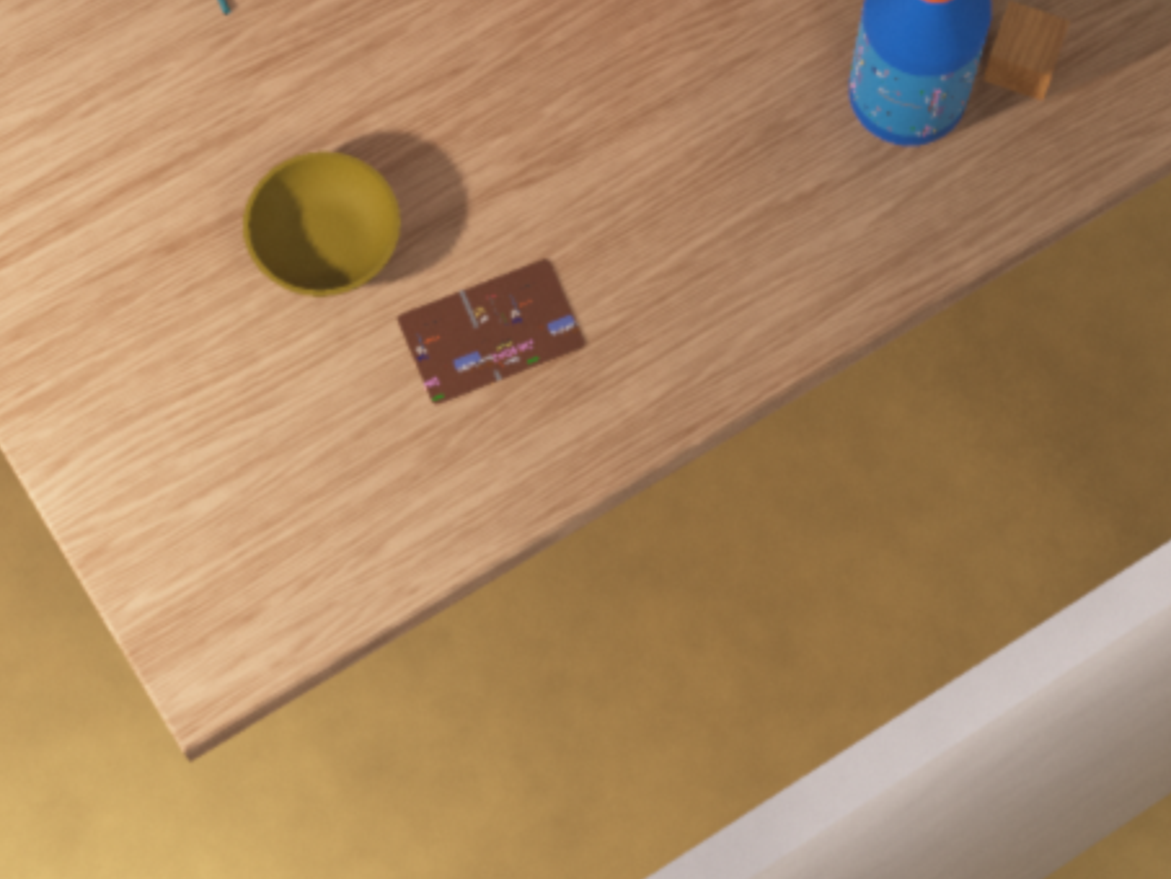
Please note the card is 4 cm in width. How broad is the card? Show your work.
Physical size ≈ 4.0 cm, as given
No estimate is needed, so the answer is 4.0 cm.
